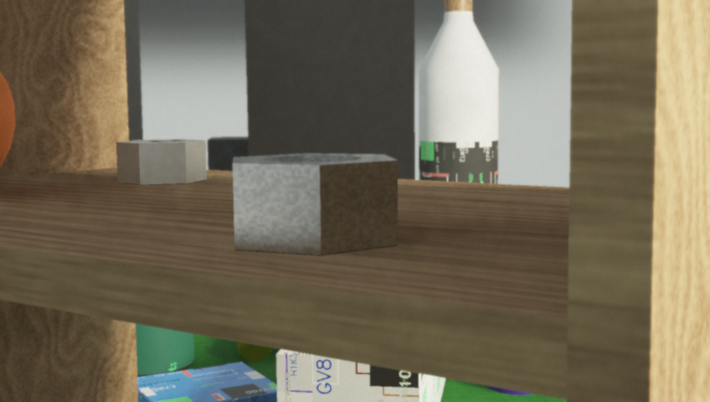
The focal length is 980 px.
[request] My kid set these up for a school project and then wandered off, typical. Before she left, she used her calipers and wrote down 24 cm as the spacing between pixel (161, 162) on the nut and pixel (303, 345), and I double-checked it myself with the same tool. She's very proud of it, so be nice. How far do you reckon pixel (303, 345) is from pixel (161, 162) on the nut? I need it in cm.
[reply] 24 centimetres
